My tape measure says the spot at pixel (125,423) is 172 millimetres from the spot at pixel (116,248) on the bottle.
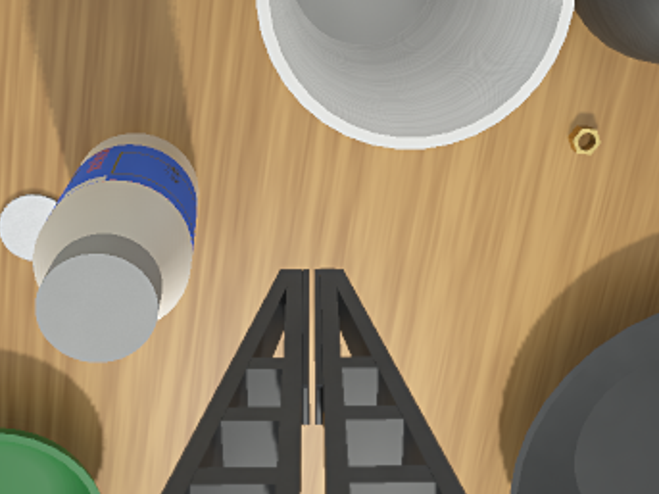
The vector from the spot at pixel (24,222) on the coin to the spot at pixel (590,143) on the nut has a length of 258 millimetres.
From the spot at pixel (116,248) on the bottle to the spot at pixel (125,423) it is 172 millimetres.
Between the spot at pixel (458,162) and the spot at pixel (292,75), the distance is 148 millimetres.
